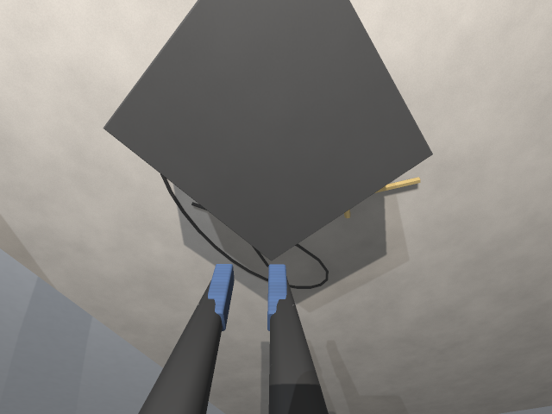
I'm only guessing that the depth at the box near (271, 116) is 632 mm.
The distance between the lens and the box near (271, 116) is 116 mm.
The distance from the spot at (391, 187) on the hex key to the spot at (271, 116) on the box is 146 mm.
